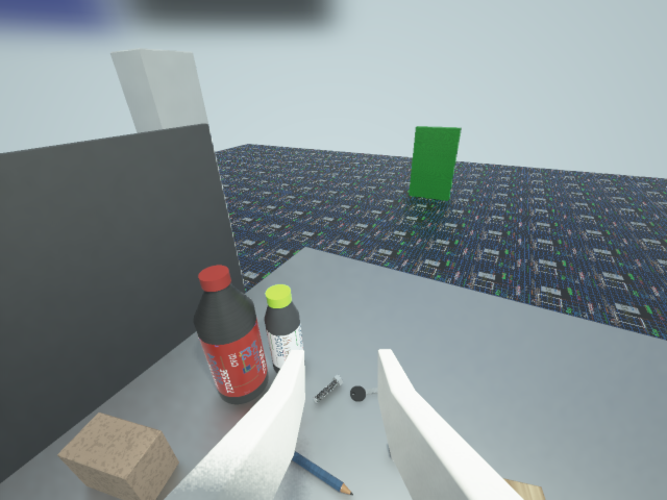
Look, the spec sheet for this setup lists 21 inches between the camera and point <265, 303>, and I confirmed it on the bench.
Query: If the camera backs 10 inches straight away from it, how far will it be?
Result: 31 inches
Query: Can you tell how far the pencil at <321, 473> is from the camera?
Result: 11.5 inches
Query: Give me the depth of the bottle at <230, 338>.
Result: 12.4 inches
